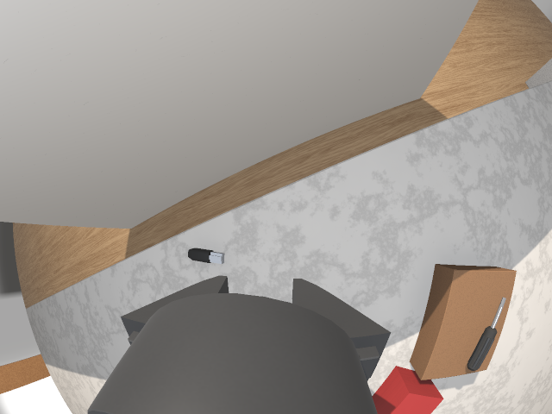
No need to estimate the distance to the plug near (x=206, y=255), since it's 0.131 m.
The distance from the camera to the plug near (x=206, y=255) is 0.131 m.
